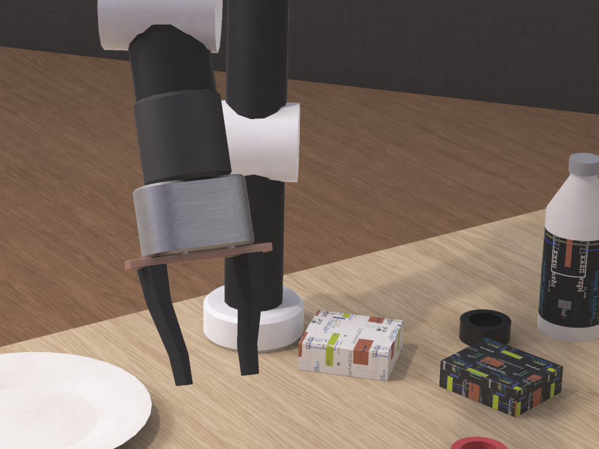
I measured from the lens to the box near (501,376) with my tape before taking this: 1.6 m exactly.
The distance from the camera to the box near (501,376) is 1.6 m.
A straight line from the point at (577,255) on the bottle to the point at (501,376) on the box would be 0.17 m long.
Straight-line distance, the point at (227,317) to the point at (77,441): 0.23 m.
